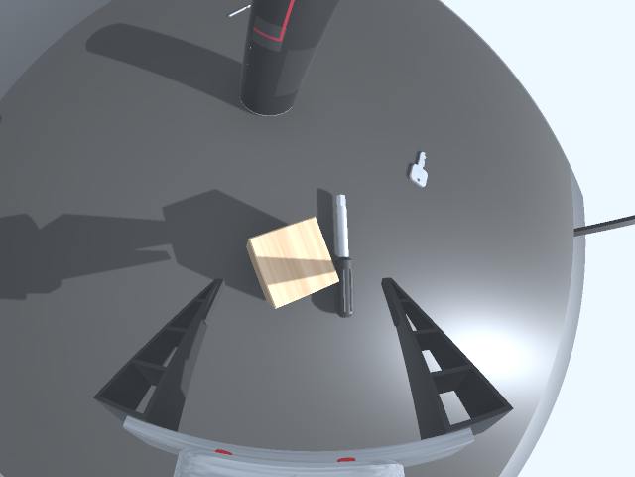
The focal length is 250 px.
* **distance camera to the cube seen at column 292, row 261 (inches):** 5.8
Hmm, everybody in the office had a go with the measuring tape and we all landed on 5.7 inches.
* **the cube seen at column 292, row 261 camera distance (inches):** 5.7
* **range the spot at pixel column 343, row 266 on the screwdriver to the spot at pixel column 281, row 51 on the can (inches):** 6.2
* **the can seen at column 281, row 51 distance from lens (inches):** 4.9
